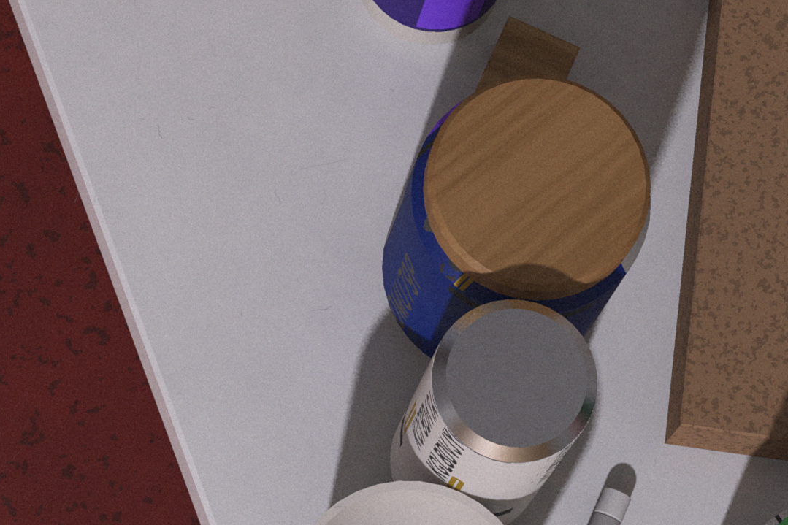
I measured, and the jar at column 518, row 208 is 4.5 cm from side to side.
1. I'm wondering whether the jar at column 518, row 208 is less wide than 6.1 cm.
yes
